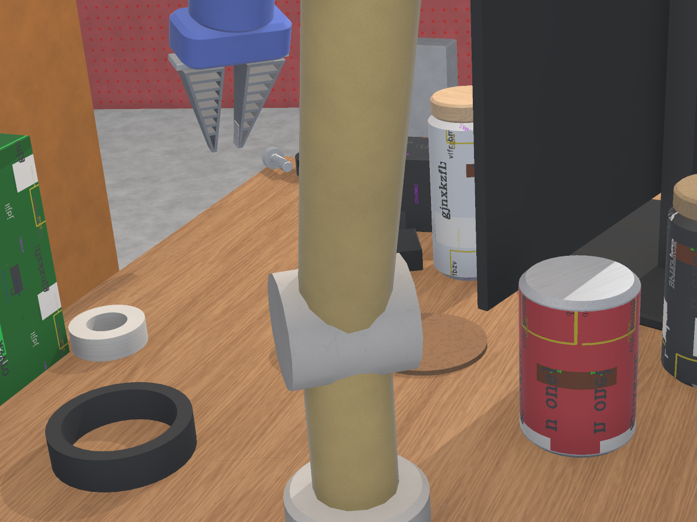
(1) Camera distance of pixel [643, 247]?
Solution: about 1000 mm
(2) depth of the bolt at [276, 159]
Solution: about 1255 mm
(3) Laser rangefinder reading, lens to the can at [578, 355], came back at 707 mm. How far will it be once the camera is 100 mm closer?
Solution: 607 mm
